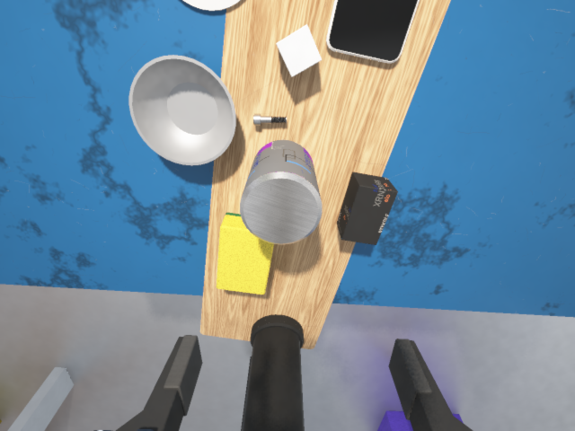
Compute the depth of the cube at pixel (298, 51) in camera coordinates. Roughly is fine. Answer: 26 cm.
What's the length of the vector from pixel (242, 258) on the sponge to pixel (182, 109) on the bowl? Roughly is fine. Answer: 19 cm.
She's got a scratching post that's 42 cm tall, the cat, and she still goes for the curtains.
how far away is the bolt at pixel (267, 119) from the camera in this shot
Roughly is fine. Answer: 31 cm.
